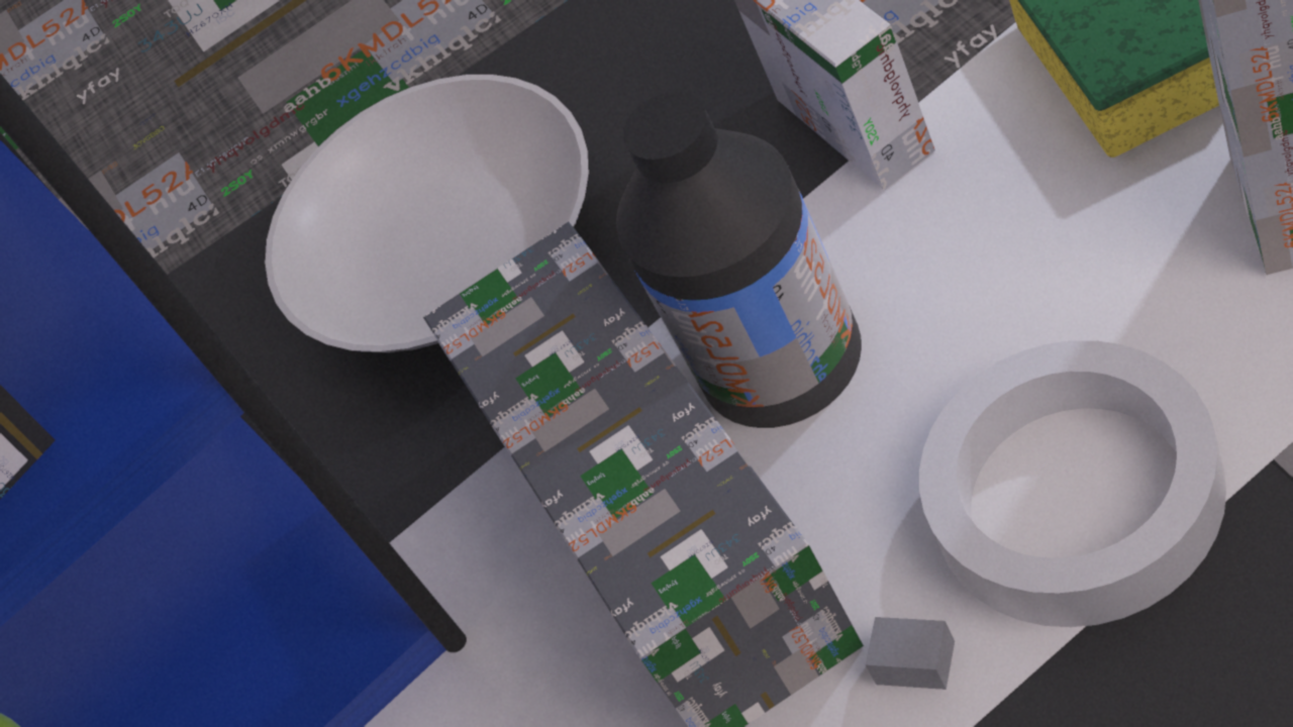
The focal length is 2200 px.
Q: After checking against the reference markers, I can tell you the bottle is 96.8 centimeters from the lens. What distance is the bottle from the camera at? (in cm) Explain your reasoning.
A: Distance ≈ 96.8 cm (as stated)
Answer: 96.8 cm
